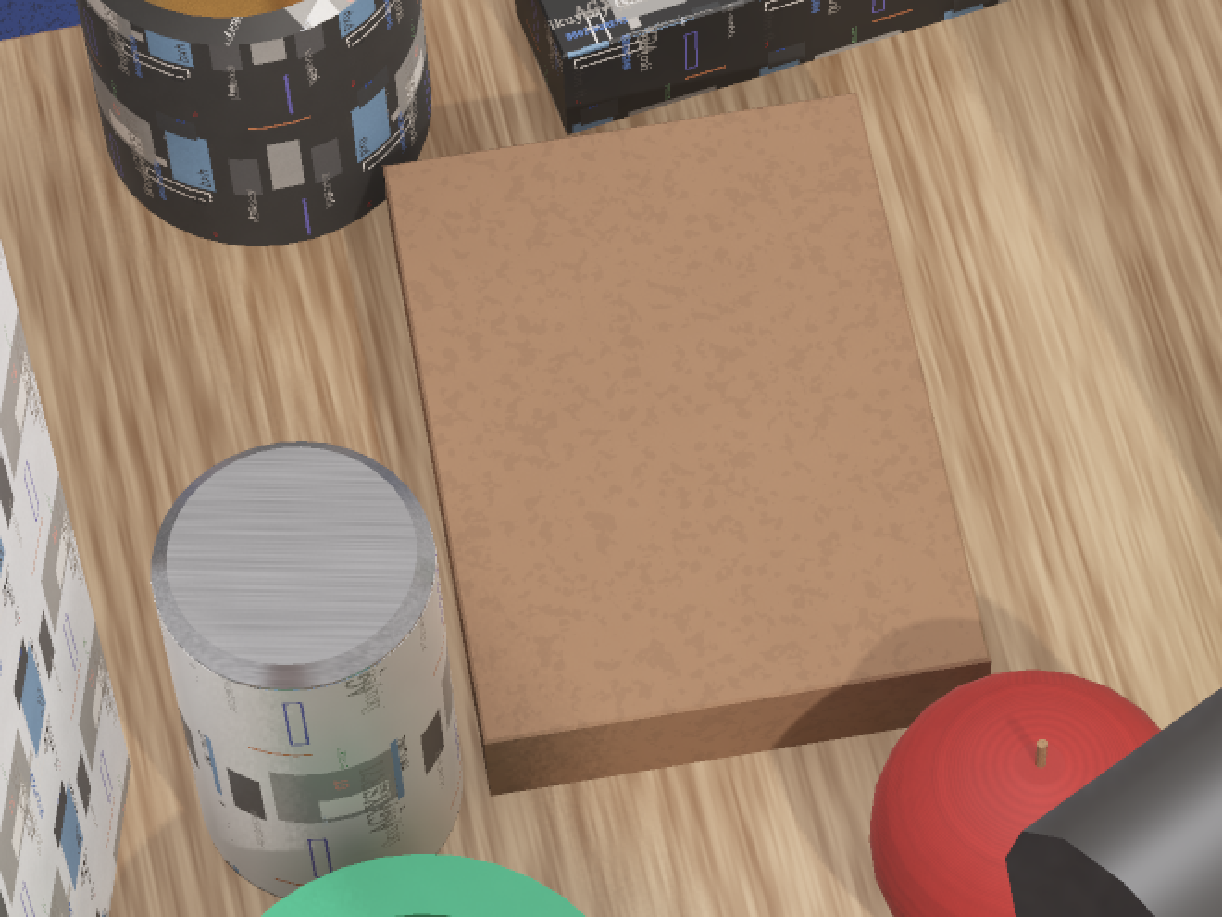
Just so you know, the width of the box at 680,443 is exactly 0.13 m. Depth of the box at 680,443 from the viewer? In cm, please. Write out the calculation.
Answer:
Physical size = 13.0 cm (as stated)
Edge pixels: (435, 483), (927, 397)
Apparent size = √((927 − 435)² + (483 − 397)²) = 499 px
Focal length ≈ 4940 px
Distance = focal length × physical size ÷ apparent size = 4940 × 13.0 ÷ 499 = 128.7 cm
